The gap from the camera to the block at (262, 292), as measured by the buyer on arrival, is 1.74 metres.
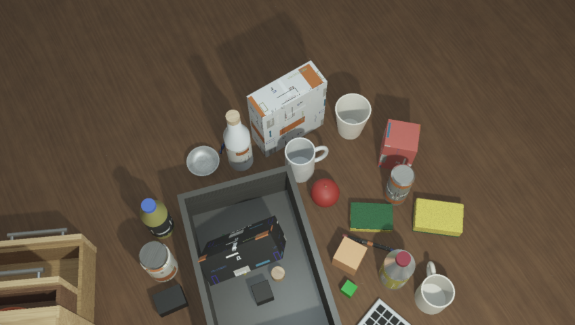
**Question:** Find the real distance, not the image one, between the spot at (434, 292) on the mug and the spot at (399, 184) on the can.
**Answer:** 0.33 metres.

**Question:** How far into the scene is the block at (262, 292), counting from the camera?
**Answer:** 1.74 metres.

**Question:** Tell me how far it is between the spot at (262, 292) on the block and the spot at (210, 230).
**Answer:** 0.26 metres.

